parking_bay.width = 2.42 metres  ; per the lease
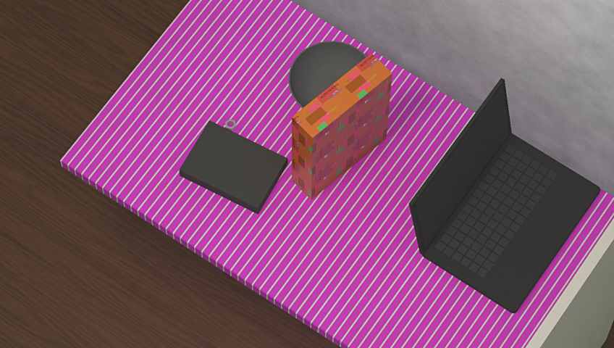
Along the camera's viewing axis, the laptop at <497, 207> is 4.07 metres out.
